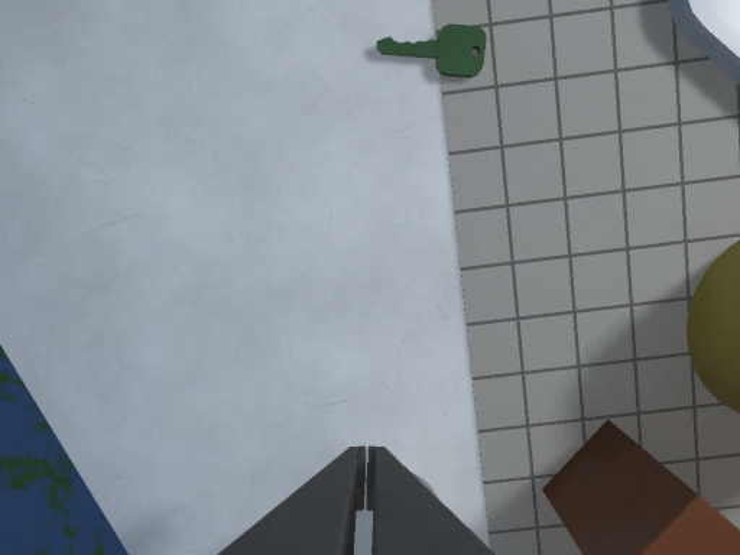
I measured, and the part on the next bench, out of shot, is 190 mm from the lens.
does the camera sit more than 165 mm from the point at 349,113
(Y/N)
Y
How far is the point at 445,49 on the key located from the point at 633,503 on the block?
about 196 mm
